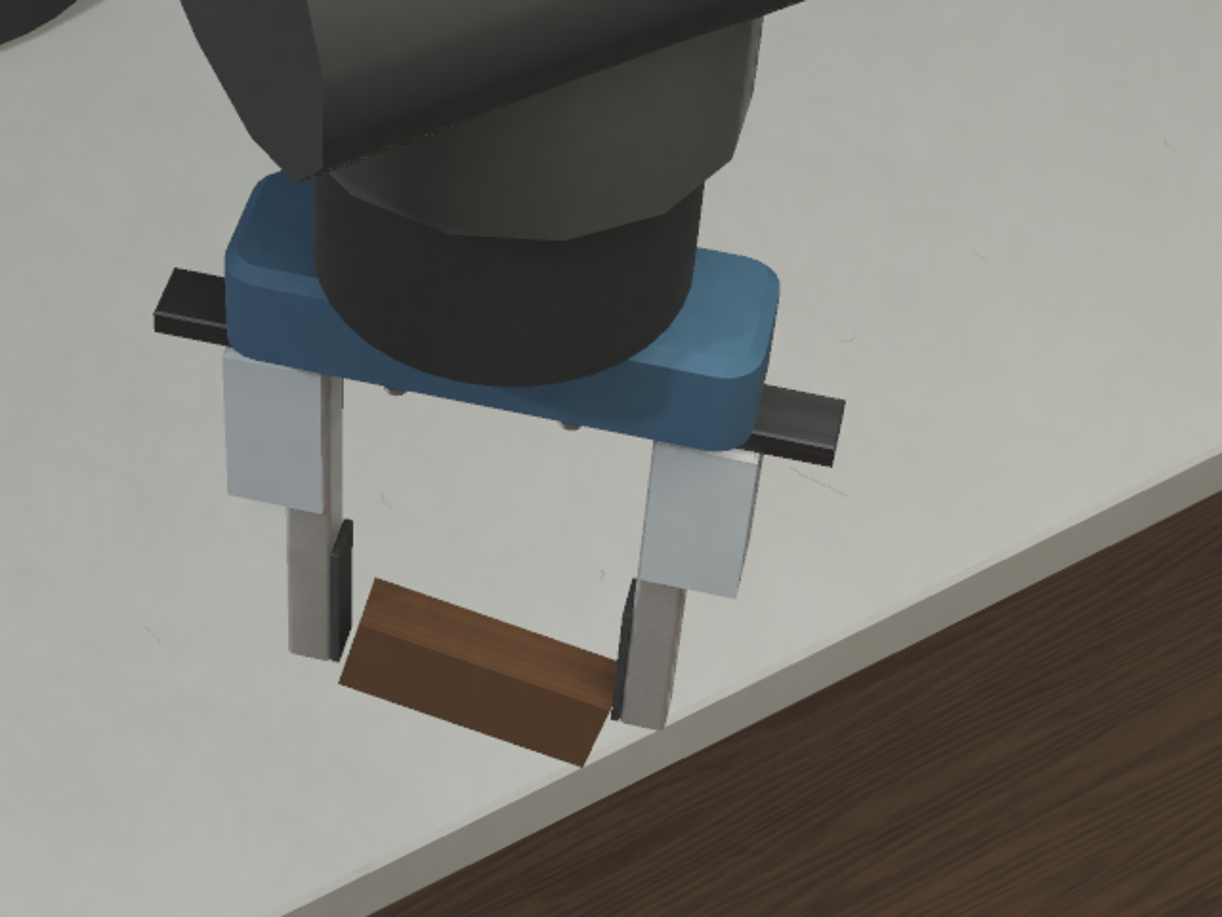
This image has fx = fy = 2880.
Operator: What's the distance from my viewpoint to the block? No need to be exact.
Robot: Around 0.61 m.
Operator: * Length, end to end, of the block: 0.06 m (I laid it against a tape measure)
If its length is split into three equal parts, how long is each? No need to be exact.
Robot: That would be 0.02 m.
